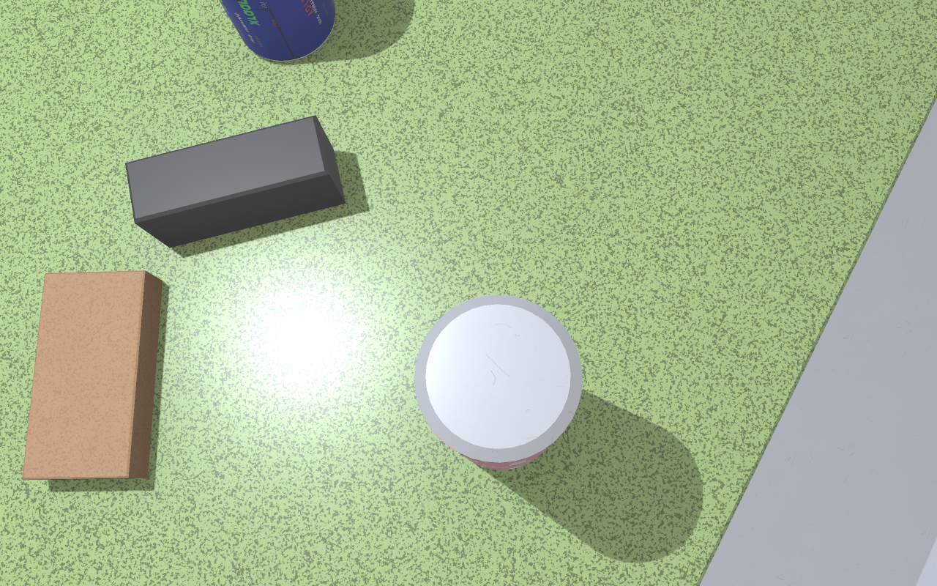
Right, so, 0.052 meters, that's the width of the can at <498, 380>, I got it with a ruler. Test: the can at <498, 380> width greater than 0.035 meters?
Yes.

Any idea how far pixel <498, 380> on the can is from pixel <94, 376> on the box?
About 0.22 meters.

